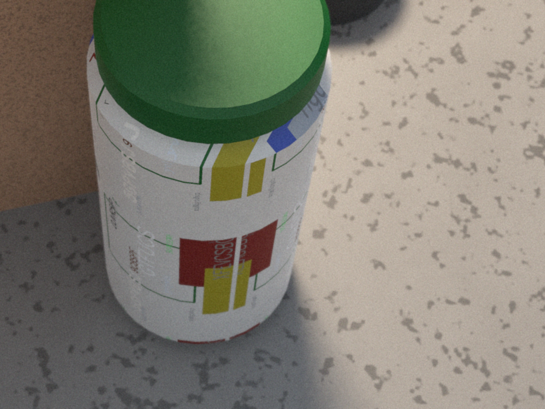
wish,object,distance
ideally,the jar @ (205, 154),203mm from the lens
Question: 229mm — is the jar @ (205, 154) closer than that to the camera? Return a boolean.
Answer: false

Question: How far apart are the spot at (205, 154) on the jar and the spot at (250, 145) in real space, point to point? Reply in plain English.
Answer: It's about 12mm.

